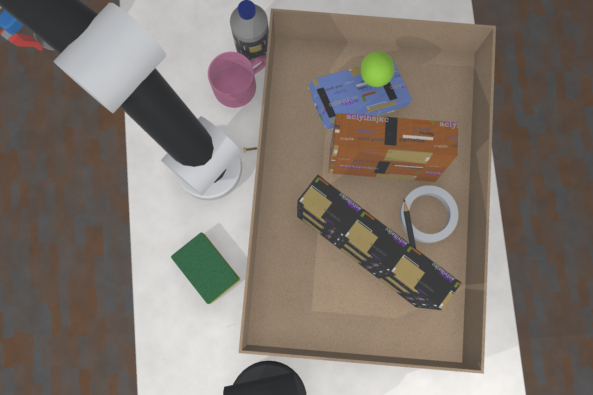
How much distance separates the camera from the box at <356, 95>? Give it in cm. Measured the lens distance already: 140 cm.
Using the given value, 140 cm.

